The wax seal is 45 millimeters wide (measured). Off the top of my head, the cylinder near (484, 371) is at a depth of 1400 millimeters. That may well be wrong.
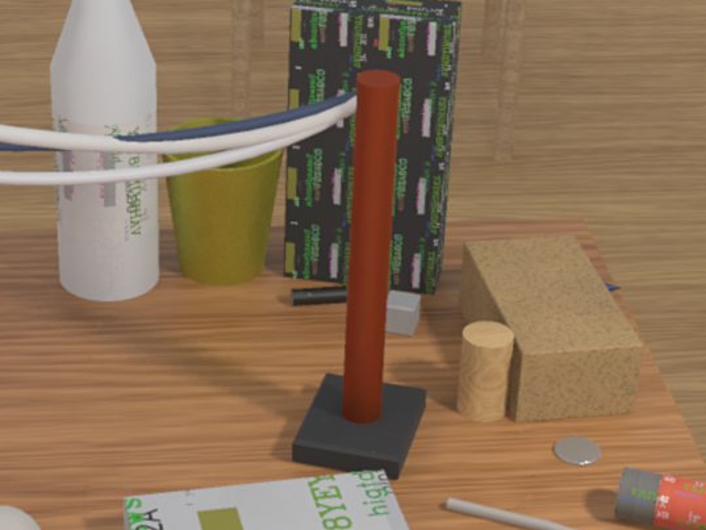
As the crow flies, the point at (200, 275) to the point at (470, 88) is 1820 millimeters.
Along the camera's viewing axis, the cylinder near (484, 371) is 988 millimeters out.
